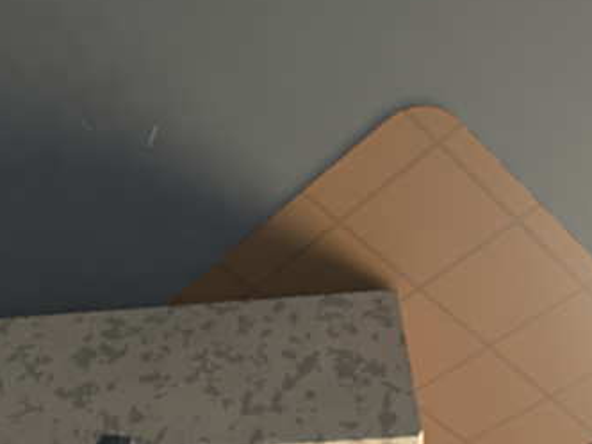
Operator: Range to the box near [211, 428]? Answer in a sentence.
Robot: It's roughly 142 mm from the lens.
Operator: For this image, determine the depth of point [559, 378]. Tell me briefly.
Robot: Approximately 192 mm.
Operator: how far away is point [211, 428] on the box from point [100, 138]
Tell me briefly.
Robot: Approximately 66 mm.
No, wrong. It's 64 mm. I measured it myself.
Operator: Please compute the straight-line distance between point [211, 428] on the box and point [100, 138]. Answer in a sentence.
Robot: That's given as 64 mm.
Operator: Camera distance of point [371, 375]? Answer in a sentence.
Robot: The camera is 146 mm from point [371, 375].
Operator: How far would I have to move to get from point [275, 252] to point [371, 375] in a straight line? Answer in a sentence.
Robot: I get 36 mm.
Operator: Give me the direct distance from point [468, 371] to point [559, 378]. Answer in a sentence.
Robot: It comes to 25 mm.
